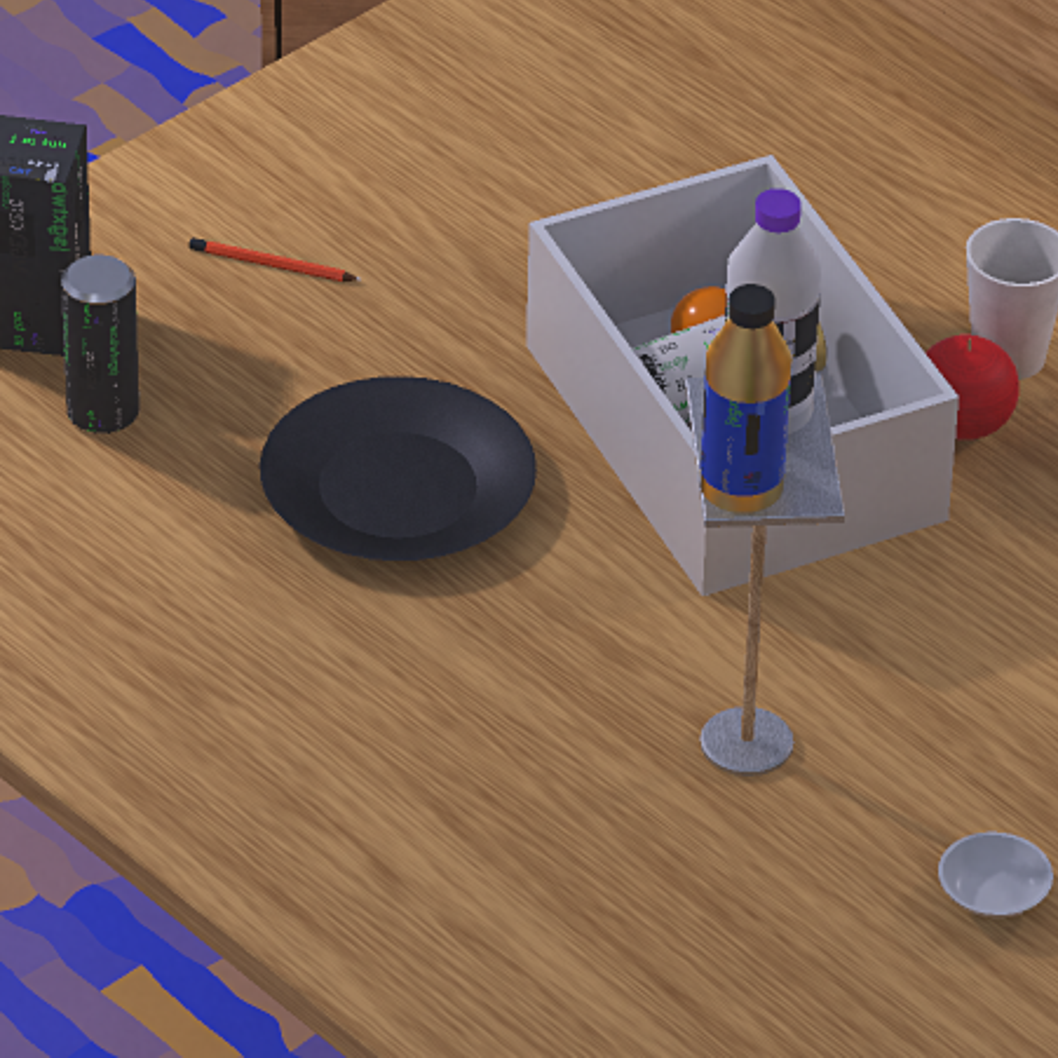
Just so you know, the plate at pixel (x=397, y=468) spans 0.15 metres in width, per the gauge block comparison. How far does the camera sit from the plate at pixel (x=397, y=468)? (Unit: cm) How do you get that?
Actual span ~ 15.0 cm (from the question)
Edge pixels: (261, 468), (536, 468)
Apparent span = 536 - 261 = 275 px
Focal length ~ 6200 px
Distance from the camera = focal length * actual span / apparent span = 6200 * 15.0 / 275 = 338.2 cm
